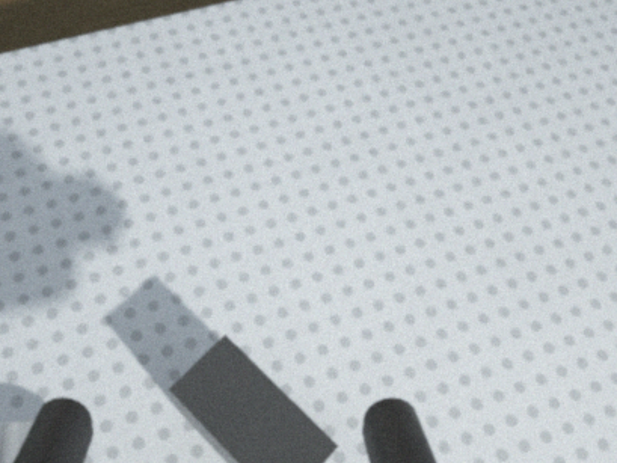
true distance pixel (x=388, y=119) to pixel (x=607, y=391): 7.2 inches
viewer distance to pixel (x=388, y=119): 14.5 inches
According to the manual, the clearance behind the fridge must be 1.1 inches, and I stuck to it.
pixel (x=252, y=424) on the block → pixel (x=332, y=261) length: 4.4 inches
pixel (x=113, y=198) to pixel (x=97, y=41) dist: 4.4 inches
